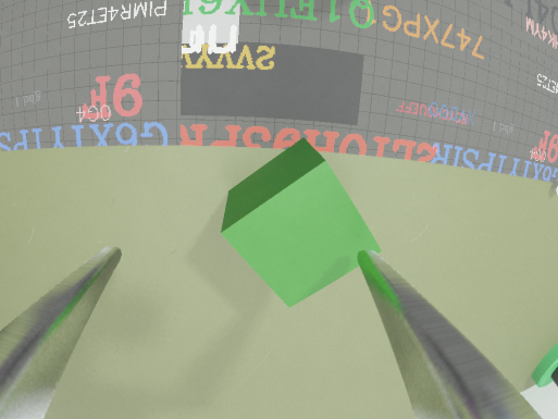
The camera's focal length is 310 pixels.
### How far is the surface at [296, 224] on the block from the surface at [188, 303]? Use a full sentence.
The distance from the surface at [296, 224] on the block to the surface at [188, 303] is 3.8 inches.

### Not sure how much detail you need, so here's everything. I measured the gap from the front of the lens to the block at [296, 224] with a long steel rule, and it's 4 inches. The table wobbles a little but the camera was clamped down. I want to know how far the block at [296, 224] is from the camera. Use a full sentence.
The z-distance from the camera to the block at [296, 224] is 4 inches.

